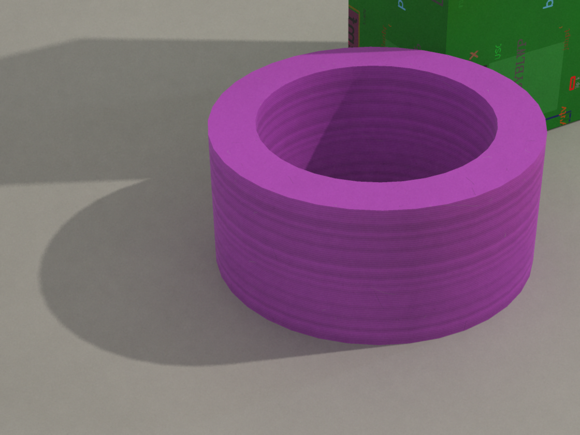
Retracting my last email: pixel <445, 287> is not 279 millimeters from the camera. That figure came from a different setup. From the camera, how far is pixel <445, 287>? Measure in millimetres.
356 millimeters

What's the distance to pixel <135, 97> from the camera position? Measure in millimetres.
501 millimeters

